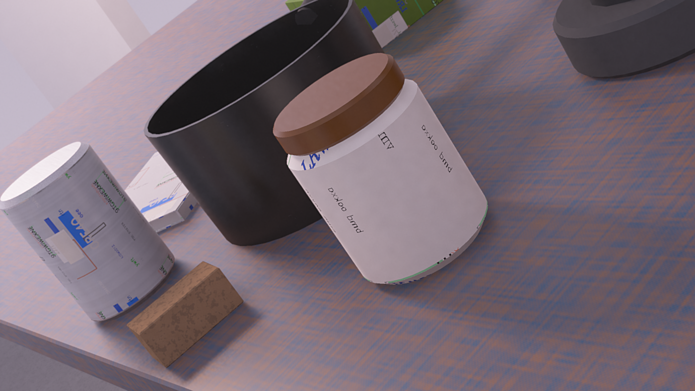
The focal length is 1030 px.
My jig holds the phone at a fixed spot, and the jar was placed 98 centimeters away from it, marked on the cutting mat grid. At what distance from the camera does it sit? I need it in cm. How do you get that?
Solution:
Depth ≈ 98.0 cm, as given
No estimate is needed, so the answer is 98.0 cm.
